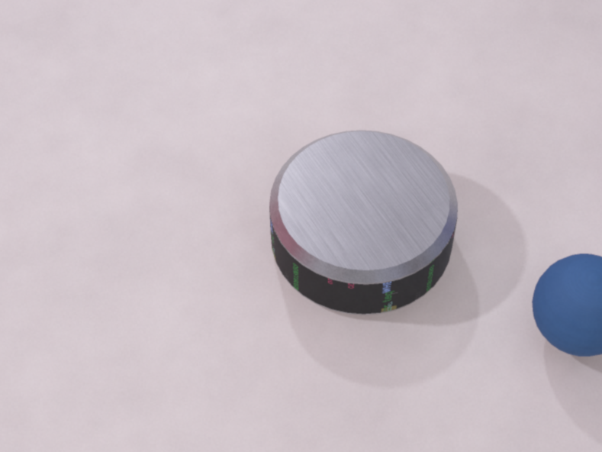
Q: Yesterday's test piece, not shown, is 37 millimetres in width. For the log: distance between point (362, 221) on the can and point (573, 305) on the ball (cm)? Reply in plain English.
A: Around 9.8 centimetres, point to point.
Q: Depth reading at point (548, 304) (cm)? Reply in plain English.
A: Its depth is about 51.1 centimetres.
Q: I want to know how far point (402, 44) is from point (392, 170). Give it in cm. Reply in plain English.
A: The distance is about 11.7 centimetres.
